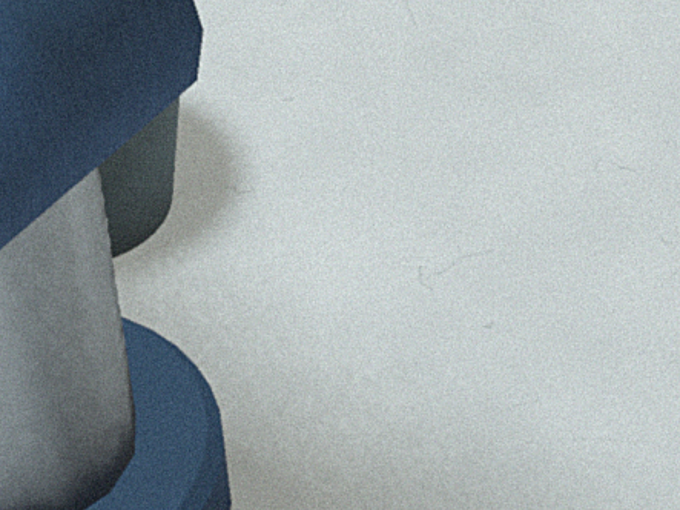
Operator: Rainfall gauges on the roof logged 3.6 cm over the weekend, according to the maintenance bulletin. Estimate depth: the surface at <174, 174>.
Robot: 86.2 cm.
